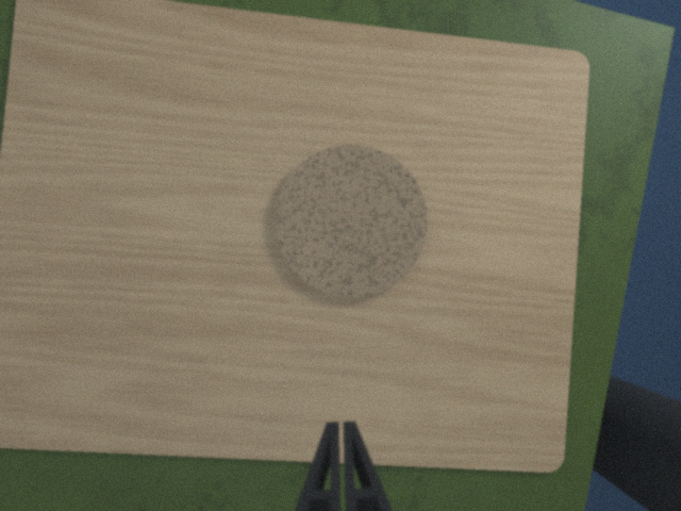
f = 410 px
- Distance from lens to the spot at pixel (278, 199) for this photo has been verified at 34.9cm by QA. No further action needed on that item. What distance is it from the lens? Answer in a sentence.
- The distance between the lens and the spot at pixel (278, 199) is 34.9cm.
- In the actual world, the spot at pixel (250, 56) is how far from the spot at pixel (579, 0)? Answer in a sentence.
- A string stretched from the spot at pixel (250, 56) to the spot at pixel (579, 0) would measure 154.3cm.
